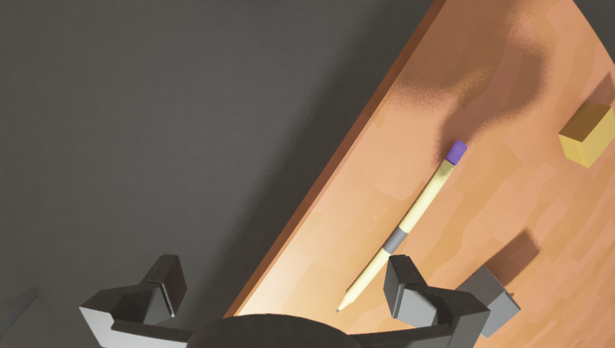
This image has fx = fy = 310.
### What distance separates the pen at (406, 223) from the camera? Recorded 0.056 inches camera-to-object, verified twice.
I think there's been a mix-up: it looks like 7.2 inches, not 0.056 inches.

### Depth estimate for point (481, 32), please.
Looks like 6 inches.

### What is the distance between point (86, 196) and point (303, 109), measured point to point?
Approximately 39.8 inches.

